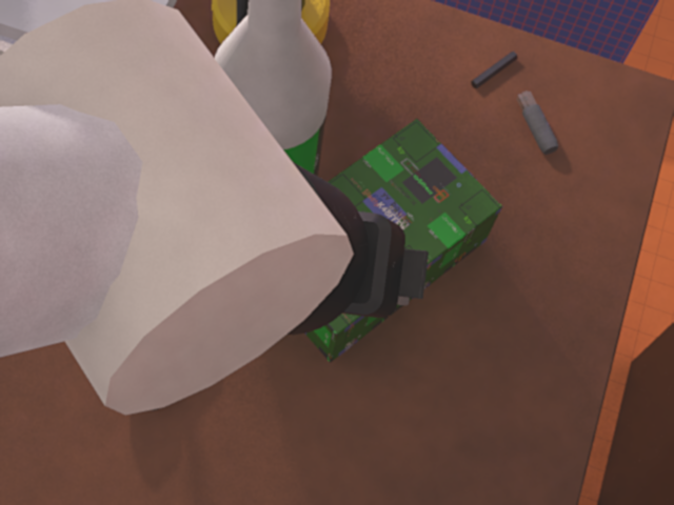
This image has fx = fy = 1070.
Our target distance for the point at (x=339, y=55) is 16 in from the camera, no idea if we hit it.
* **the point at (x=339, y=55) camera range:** 36 in.
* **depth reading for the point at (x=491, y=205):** 31.3 in.
